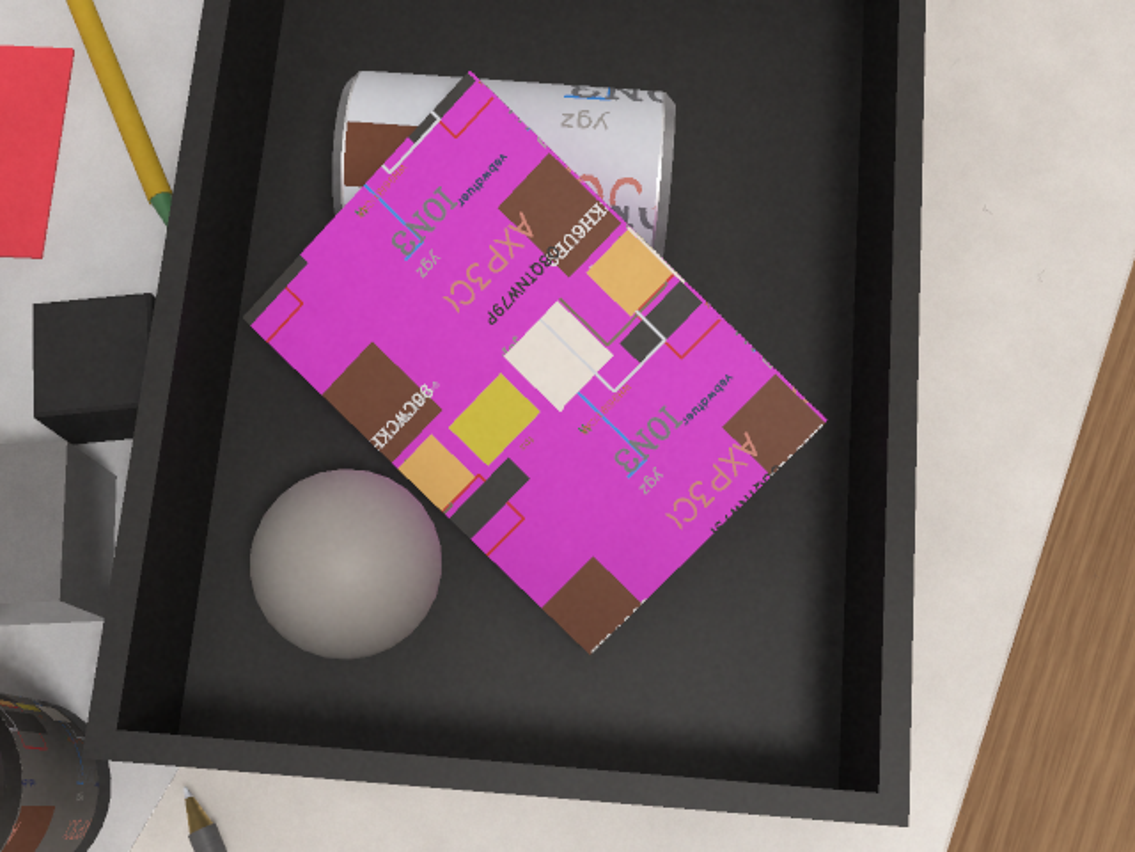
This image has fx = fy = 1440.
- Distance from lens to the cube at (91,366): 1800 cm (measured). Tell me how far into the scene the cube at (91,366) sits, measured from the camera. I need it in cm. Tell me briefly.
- It looks closer to 51.9 cm, so I'd double-check that 1800 cm.
